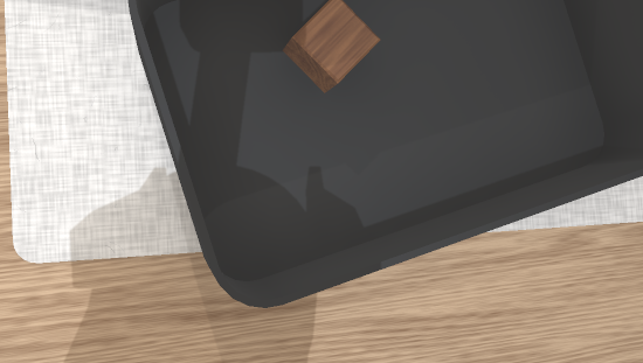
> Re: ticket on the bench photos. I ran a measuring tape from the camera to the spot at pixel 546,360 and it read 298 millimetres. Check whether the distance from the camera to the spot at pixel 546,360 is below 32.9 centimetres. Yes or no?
Yes
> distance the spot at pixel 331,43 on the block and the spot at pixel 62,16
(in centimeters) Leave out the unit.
10.5
